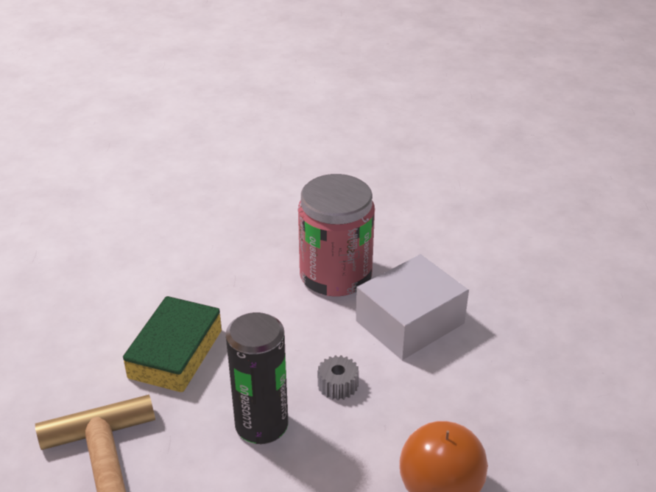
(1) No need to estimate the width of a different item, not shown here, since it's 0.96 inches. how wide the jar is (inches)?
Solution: 3.3 inches
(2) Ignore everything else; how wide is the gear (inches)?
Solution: 1.6 inches
